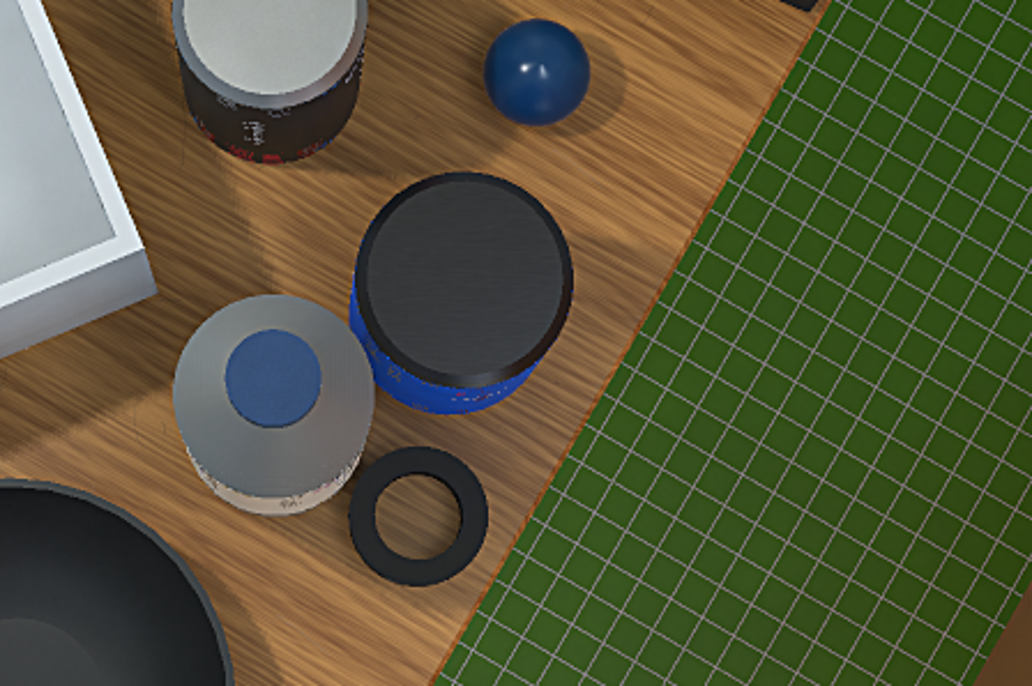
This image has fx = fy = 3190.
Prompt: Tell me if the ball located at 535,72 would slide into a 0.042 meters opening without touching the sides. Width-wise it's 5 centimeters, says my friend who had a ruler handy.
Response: No.

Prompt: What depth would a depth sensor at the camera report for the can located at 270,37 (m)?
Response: 1.366

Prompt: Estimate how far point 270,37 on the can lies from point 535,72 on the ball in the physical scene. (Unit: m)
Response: 0.161

